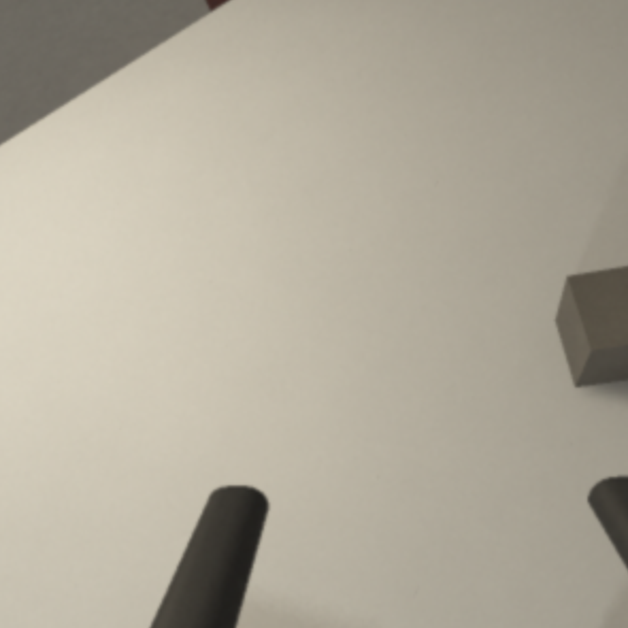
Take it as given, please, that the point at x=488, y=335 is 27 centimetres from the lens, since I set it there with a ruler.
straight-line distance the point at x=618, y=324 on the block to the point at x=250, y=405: 20 centimetres
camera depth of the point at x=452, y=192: 33.5 centimetres
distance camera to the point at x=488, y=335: 27 centimetres
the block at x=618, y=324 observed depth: 20.9 centimetres
